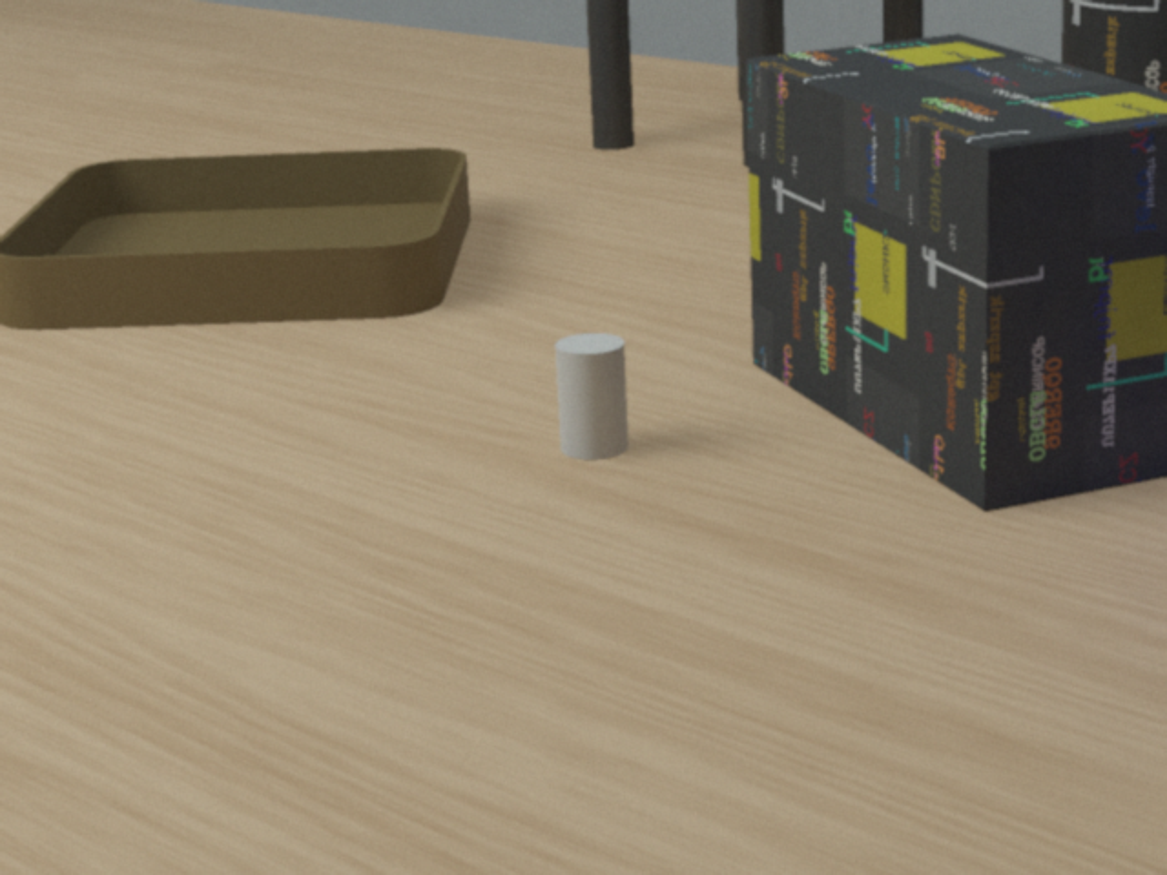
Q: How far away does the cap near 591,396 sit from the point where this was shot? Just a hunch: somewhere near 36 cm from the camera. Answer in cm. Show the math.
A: Actual size ≈ 1.7 cm
Endpoints: (558, 397), (625, 395)
Apparent size = √((625 - 558)² + (397 - 395)²) = 67 px
Focal length ≈ 2340 px
Depth = focal length · actual size / apparent size = 2340 · 1.7 / 67 = 59.4 cm
